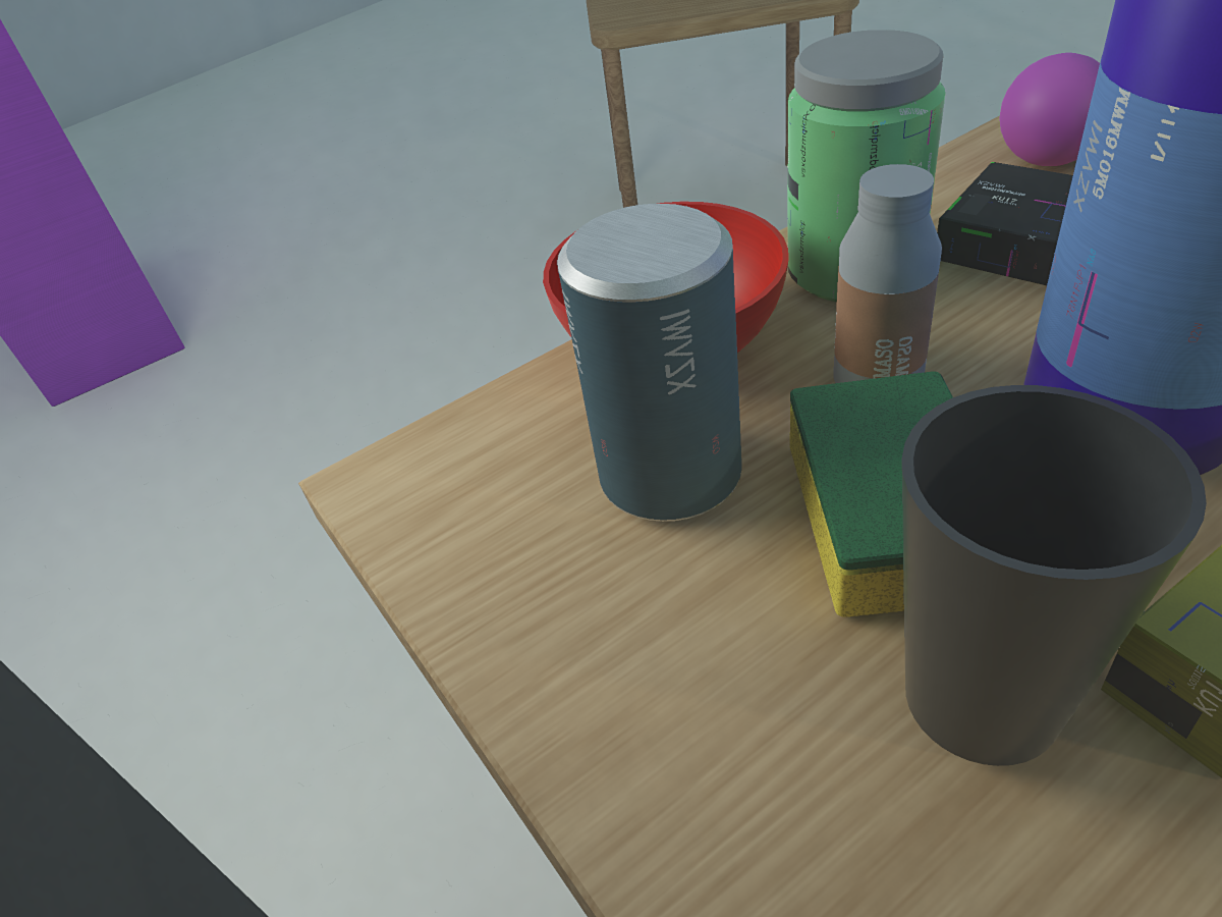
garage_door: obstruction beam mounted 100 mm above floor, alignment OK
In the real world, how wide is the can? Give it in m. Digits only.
0.062

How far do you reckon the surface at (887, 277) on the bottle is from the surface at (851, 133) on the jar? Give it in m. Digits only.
0.088

